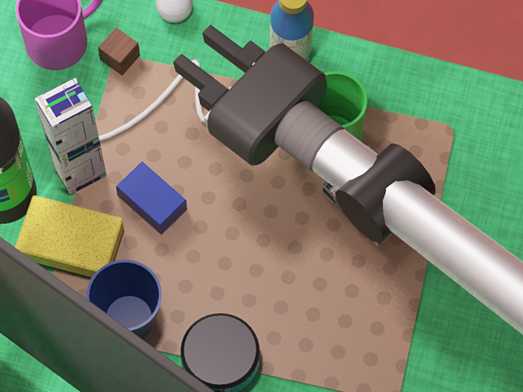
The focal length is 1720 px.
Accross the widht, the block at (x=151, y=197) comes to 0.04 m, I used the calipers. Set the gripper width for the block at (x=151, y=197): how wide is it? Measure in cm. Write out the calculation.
True size ≈ 4.0 cm (your figure)
No estimate is needed, so the answer is 4.0 cm.
